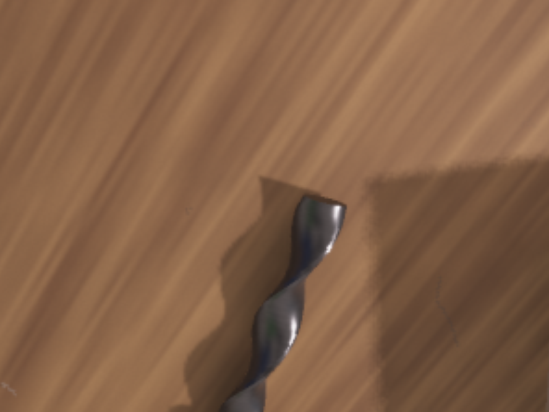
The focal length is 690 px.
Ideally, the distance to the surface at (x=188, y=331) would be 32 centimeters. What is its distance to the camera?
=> around 18.9 centimeters
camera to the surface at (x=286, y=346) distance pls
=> around 18.3 centimeters
